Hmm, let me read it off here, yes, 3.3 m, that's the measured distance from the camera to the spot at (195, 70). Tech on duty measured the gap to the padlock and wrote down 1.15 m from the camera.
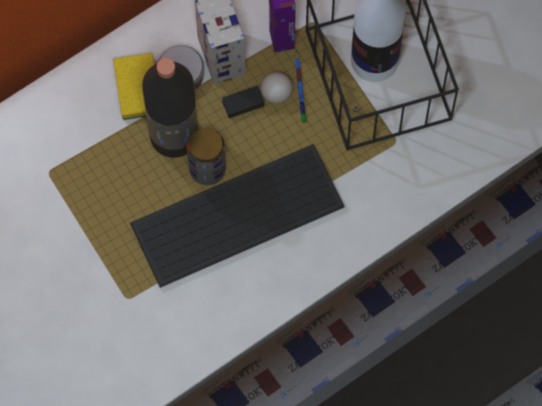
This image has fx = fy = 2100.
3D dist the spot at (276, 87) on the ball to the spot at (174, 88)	0.25 m
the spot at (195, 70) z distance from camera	3.3 m
